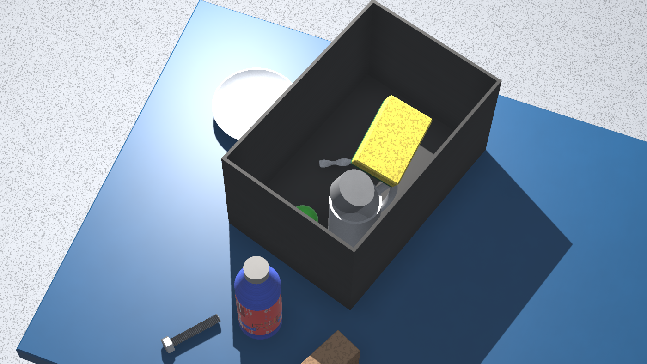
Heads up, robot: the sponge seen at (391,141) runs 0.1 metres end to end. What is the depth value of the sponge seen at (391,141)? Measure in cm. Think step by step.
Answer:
Real span ~ 10.0 cm (given)
Opposite edges: (372, 176), (410, 106)
Apparent span = sqrt((410 - 372)**2 + (176 - 106)**2) = 80 px
Focal length ~ 1320 px
Distance from the camera = focal length * real span / apparent span = 1320 * 10.0 / 80 = 165.0 cm
